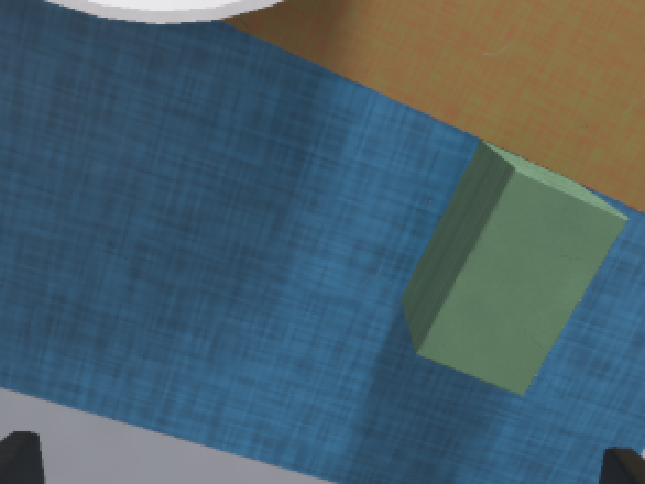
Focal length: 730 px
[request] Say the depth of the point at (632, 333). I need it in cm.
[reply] approx. 26.7cm
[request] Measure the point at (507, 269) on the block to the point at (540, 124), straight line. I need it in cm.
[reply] approx. 6cm
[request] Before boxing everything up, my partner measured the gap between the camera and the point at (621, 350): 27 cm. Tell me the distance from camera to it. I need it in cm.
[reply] 27cm
